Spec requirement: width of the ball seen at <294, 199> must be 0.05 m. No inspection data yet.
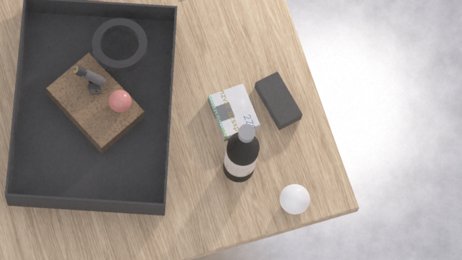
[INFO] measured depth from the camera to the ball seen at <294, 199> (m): 2.98
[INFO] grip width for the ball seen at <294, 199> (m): 0.06
